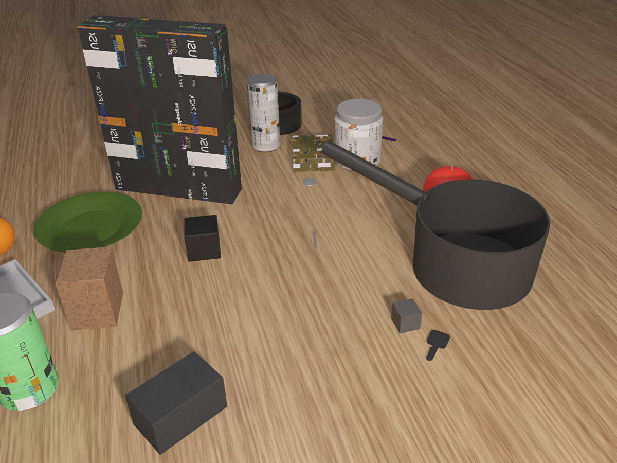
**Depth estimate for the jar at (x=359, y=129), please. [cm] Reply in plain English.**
It's about 104.2 cm away.

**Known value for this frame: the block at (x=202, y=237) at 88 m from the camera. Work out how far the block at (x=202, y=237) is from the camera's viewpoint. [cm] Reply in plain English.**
About 88 cm, going by the photo. Is 88 m a typo?

